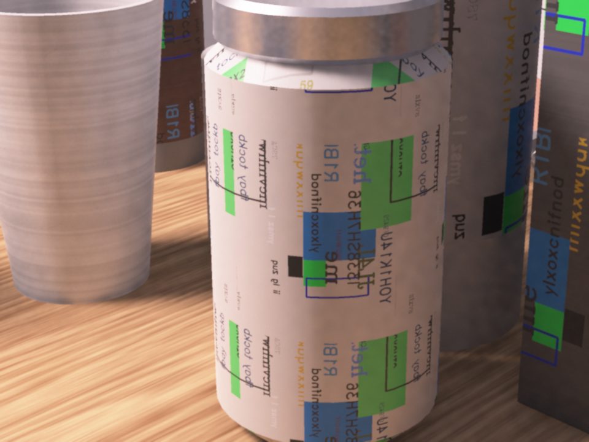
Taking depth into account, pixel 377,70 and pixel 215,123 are 49 mm apart.
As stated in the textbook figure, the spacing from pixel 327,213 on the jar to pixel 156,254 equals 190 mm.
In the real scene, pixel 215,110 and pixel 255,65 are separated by 21 mm, point to point.
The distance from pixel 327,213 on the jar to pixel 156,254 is 190 mm.
